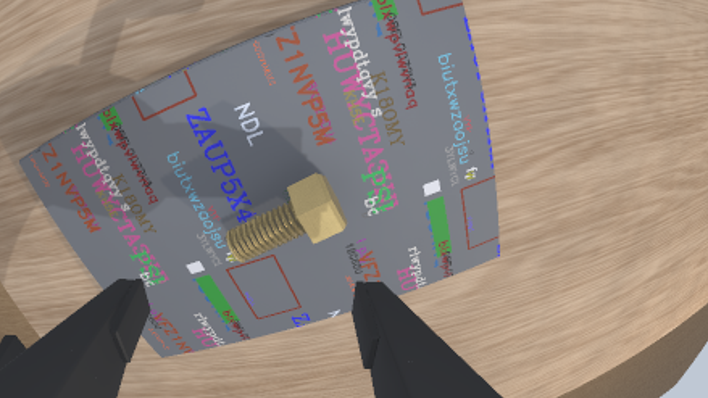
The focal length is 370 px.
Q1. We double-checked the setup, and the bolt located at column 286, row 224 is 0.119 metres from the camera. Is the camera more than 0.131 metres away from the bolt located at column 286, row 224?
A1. no

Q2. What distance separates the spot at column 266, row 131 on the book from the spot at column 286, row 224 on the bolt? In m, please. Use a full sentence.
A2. Between the spot at column 266, row 131 on the book and the spot at column 286, row 224 on the bolt, the distance is 0.032 metres.

